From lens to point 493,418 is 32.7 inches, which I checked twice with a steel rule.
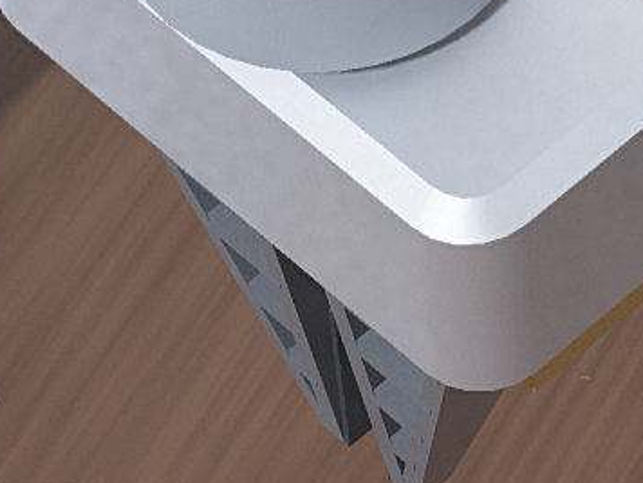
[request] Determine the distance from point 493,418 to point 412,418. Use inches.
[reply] around 5.4 inches
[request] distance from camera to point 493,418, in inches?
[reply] 32.7 inches
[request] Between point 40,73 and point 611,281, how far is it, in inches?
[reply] around 10 inches
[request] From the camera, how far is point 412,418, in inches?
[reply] around 27.3 inches
